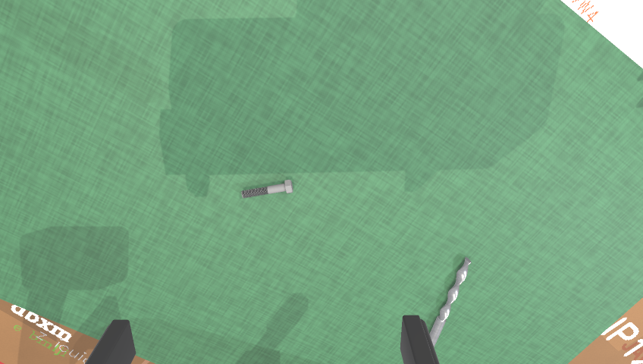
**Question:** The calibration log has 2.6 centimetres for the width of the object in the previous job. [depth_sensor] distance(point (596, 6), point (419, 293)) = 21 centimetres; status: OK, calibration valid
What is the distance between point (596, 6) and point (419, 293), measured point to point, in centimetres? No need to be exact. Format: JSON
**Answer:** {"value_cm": 21}

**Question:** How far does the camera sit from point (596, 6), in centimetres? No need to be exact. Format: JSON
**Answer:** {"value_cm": 26}

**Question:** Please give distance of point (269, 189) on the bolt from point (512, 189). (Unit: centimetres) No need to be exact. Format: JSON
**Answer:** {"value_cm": 16}

